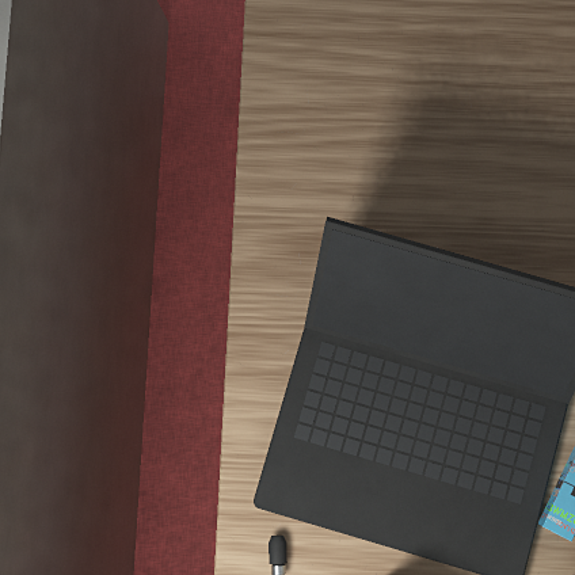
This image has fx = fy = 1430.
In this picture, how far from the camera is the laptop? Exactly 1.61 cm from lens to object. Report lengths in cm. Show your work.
1.61 cm can't be right, so I'll go by the picture.
True span: about 30.9 cm
Edge pixels: (293, 364), (558, 439)
Span in pixels = sqrt((558 - 293)^2 + (439 - 364)^2) = 275 px
Depth = focal length * true span / span in pixels = 1430 * 30.9 / 275 = 160.7 cm
